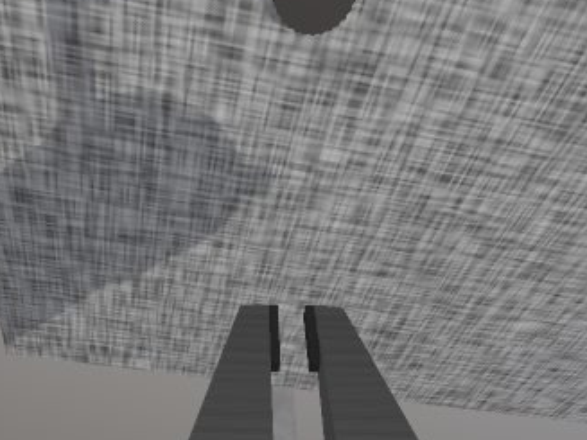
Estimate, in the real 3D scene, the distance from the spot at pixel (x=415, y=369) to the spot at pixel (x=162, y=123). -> My estimate is 259 millimetres.
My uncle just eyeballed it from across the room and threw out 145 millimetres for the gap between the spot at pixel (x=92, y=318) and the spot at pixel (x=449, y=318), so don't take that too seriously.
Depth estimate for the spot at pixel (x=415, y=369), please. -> Looks like 355 millimetres.
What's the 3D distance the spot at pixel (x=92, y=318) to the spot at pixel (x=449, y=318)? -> They're about 237 millimetres apart.
